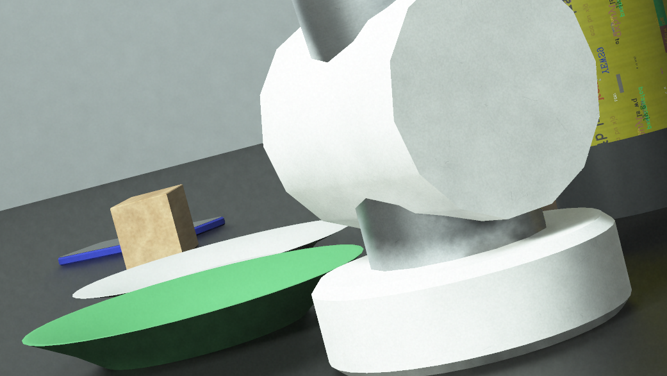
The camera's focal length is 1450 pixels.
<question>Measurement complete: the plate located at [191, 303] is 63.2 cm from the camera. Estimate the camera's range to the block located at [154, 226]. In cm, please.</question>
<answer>92.2 cm from the camera.</answer>
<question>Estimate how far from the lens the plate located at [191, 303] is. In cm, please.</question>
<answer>It's 63.2 cm away.</answer>
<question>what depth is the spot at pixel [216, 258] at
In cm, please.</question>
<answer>The camera is 81.2 cm from the spot at pixel [216, 258].</answer>
